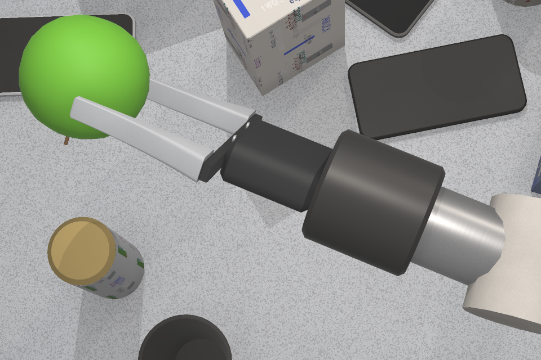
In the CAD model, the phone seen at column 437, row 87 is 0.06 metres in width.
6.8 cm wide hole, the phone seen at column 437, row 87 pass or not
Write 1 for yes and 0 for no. 1
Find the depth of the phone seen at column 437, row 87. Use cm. The camera is 82.5 cm from the phone seen at column 437, row 87.
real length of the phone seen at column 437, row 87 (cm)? 12.4 cm.
